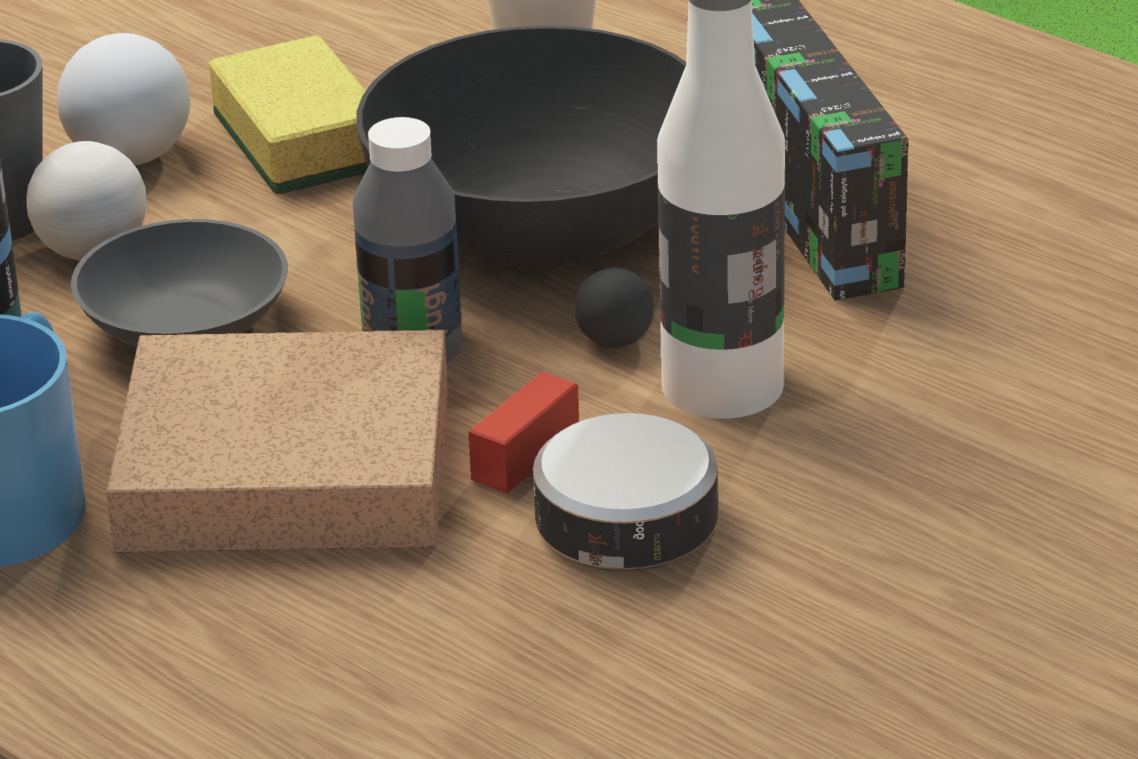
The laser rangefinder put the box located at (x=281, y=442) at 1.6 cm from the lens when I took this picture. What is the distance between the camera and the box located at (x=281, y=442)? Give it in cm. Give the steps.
1.6 cm can't be right, so I'll go by the picture.
True span ≈ 15.2 cm
Endpoints: (116, 443), (444, 438)
Span in pixels = √((444 − 116)² + (443 − 438)²) = 328 px
Focal length ≈ 3480 px
Distance from the camera = focal length × true span / span in pixels = 3480 × 15.2 / 328 = 161.3 cm
